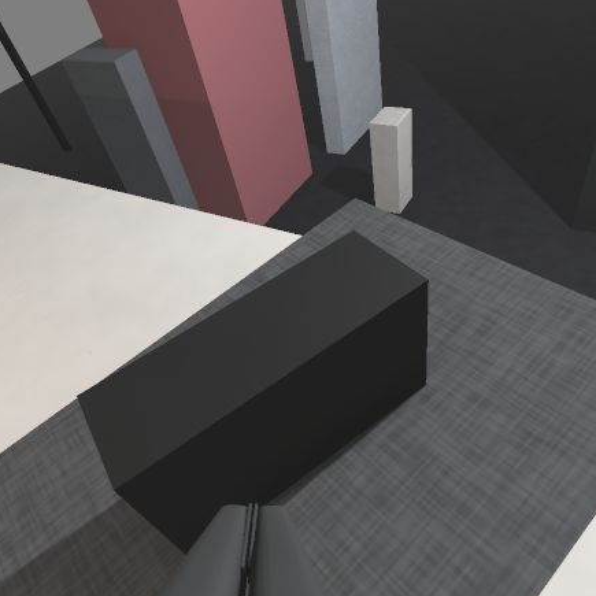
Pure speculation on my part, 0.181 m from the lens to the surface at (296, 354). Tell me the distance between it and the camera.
0.194 m
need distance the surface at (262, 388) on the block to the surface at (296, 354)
0.02 m
